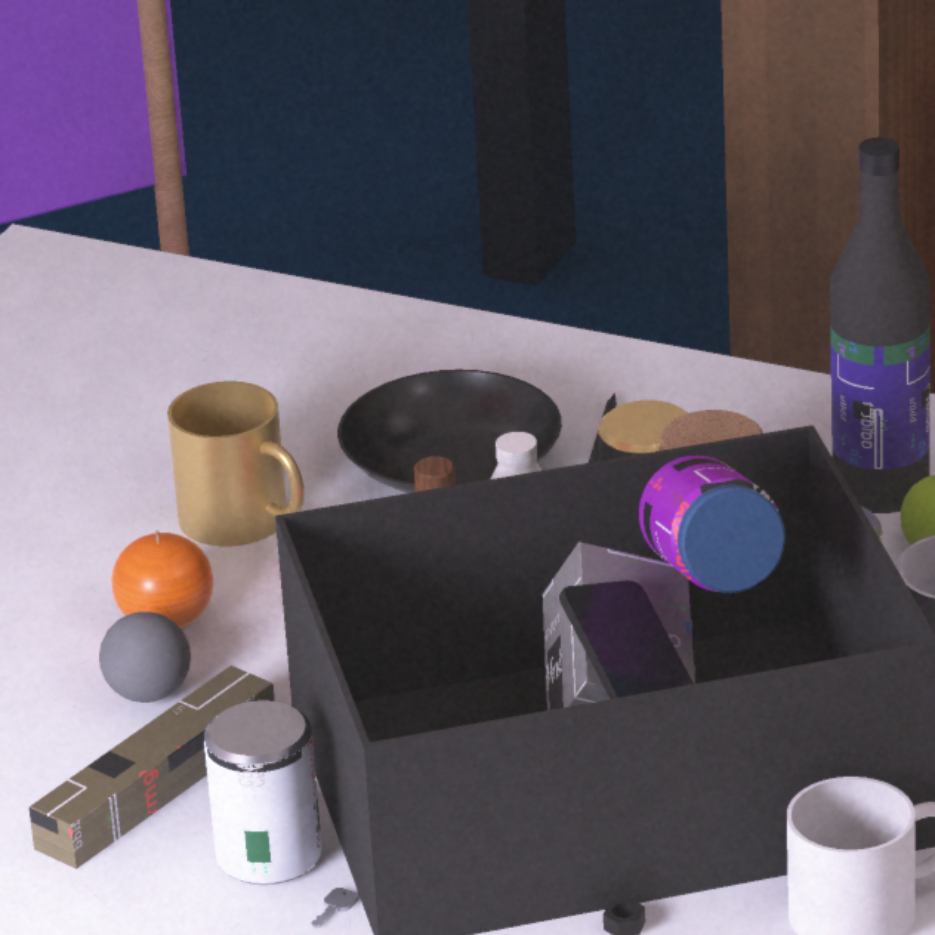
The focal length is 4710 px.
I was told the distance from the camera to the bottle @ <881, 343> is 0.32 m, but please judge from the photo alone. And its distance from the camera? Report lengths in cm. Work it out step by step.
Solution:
Real size ≈ 7.5 cm
Edges: (830, 325), (929, 325)
Apparent size = 929 − 830 = 99 px
Depth = focal length × real size ÷ apparent size = 4710 × 7.5 ÷ 99 = 356.8 cm
